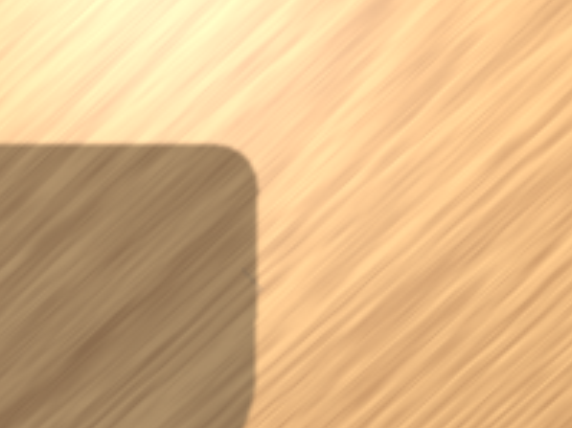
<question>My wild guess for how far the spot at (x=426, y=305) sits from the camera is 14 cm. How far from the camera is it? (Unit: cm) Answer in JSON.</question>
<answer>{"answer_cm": 16.5}</answer>
